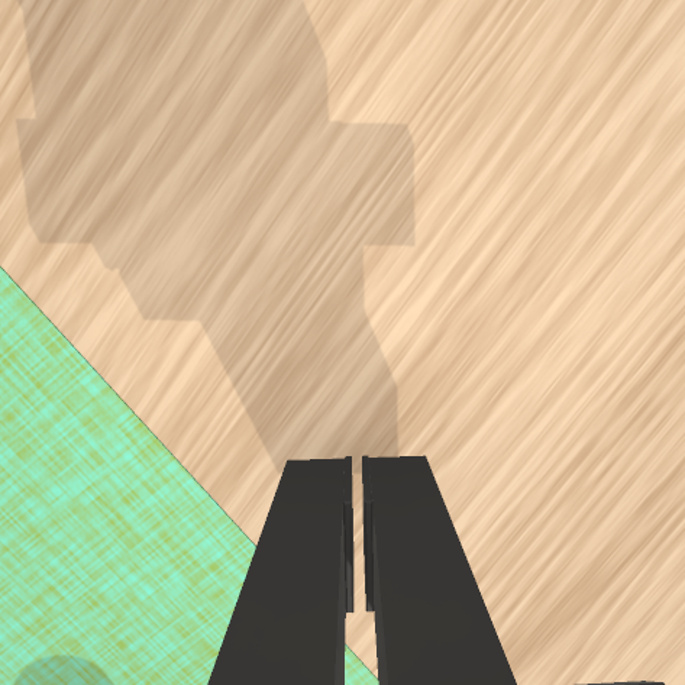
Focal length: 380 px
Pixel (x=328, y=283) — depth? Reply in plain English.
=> It's roughly 9.8 cm from the lens.
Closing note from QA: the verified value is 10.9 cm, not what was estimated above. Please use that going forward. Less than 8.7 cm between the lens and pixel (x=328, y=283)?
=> Nope
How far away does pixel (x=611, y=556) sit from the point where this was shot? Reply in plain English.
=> The depth is 11.8 cm.
